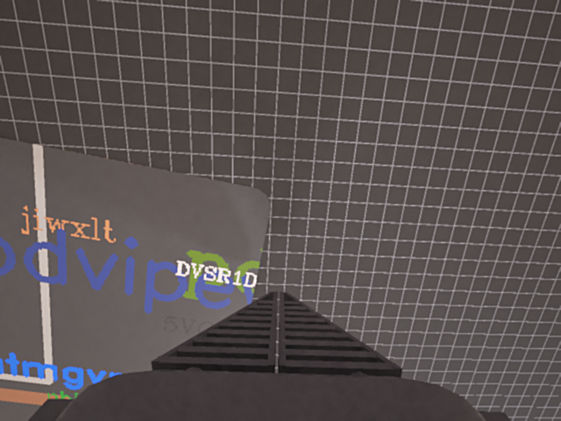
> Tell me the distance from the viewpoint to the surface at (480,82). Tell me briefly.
Somewhere near 0.098 meters.
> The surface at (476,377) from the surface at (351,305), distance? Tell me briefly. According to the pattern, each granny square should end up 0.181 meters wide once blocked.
I get 0.09 meters.
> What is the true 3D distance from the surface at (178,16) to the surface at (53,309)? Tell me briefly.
Straight line: 0.141 meters.
